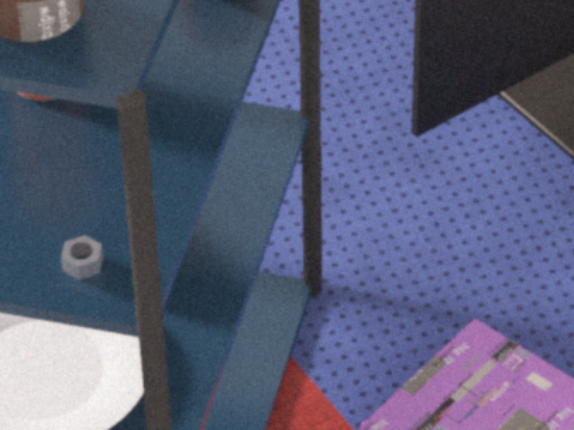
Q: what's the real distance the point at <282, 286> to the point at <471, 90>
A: 0.9 ft
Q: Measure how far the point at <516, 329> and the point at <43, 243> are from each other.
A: 2.1 ft
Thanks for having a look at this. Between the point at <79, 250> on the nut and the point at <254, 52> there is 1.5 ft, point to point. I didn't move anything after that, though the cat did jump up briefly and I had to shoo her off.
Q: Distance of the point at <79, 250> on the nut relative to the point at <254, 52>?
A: 1.5 ft
